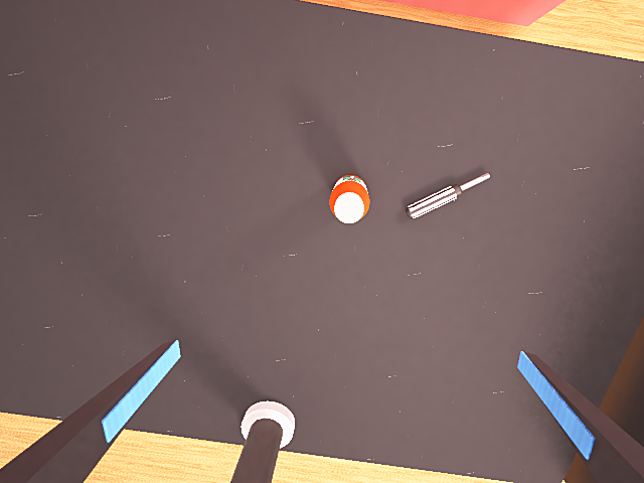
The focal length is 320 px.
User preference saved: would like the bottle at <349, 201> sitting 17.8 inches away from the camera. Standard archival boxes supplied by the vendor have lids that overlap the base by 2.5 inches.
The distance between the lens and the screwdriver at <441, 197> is 16.1 inches.
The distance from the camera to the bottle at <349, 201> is 12.4 inches.
